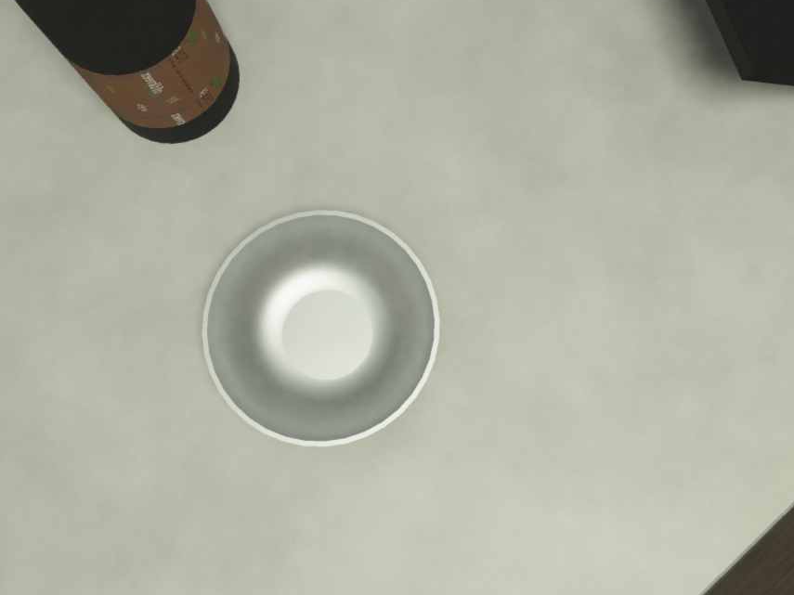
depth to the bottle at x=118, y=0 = 803 millimeters
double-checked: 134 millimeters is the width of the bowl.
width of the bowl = 134 millimeters
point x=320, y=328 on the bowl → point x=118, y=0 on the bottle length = 265 millimeters
